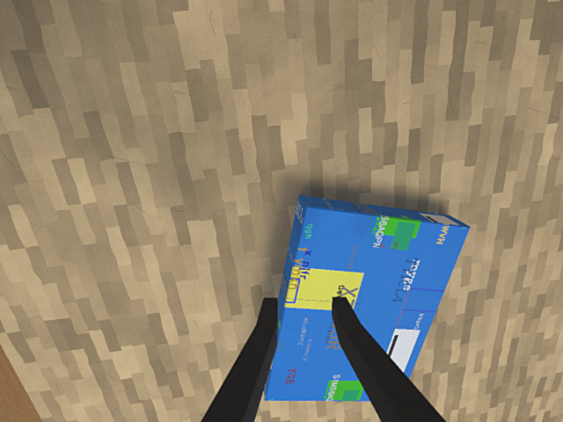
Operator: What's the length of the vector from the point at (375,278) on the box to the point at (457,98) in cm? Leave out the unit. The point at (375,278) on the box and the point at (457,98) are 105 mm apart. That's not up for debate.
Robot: 10.5
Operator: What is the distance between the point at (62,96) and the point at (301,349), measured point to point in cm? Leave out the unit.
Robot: 17.7
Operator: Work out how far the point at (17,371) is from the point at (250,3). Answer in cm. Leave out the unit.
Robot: 23.9
